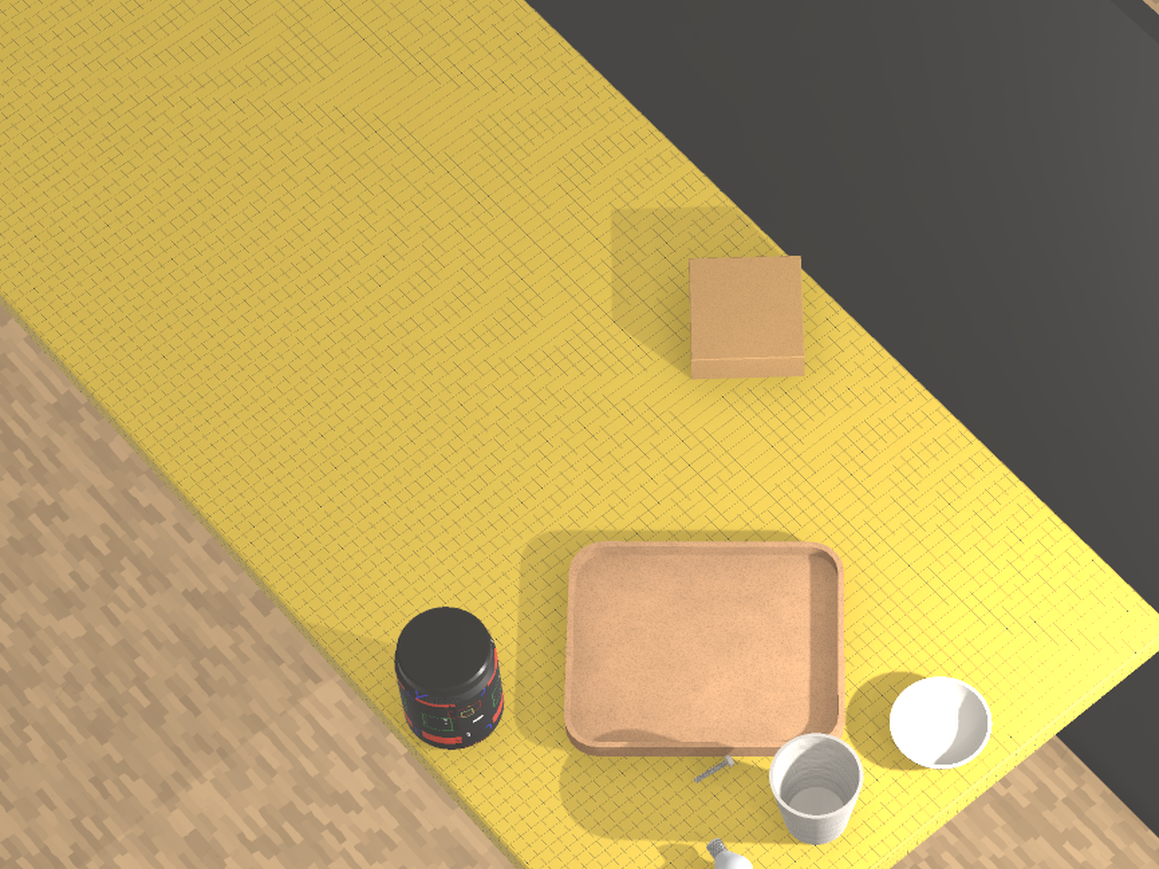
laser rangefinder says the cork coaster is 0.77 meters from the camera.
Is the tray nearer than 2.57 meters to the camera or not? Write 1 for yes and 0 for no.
0
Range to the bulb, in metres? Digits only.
3.15
